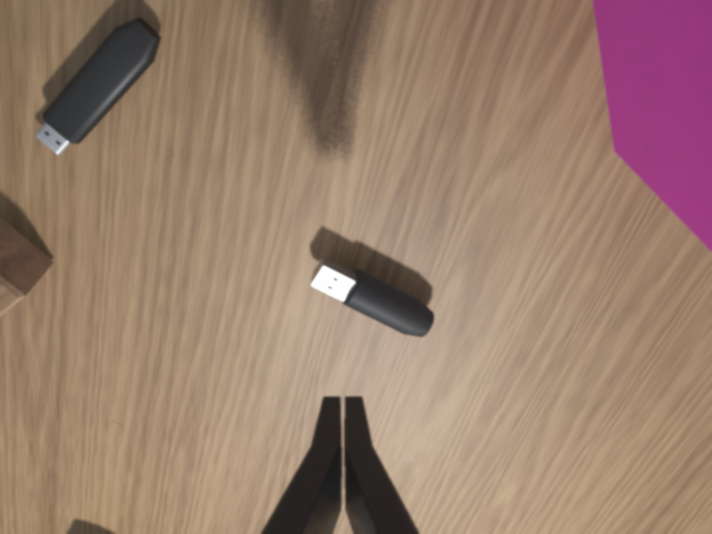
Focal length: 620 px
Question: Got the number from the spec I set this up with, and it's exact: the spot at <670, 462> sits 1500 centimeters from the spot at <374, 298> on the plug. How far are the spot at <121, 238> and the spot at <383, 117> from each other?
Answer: 9.1 centimeters

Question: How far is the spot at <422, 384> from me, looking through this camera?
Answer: 22.5 centimeters

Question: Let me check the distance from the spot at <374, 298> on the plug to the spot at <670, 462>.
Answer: 1500 centimeters can't be right. It looks like about 14.7 centimeters.

